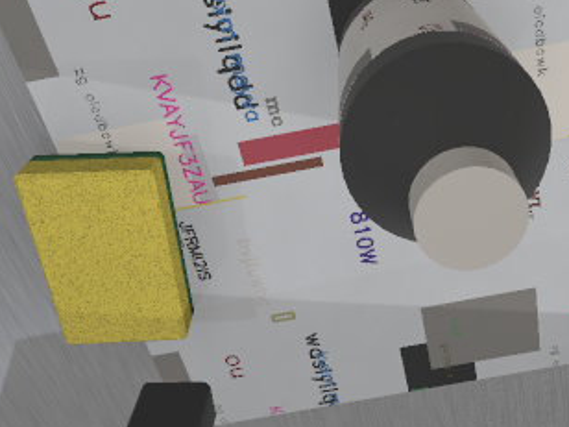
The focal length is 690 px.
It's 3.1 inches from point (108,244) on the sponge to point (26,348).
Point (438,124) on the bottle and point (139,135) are 5.4 inches apart.
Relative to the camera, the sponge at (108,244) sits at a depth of 9.7 inches.
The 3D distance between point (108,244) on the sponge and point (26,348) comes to 3.1 inches.
